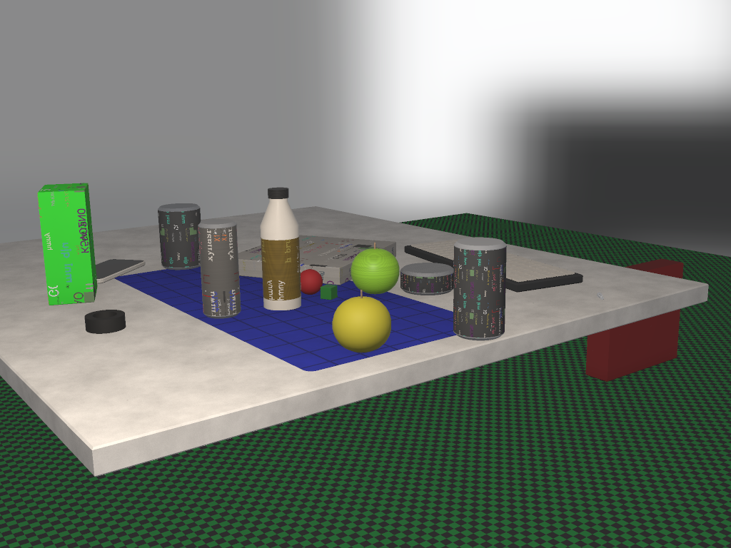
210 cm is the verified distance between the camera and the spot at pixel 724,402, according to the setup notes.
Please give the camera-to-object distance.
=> 210 cm
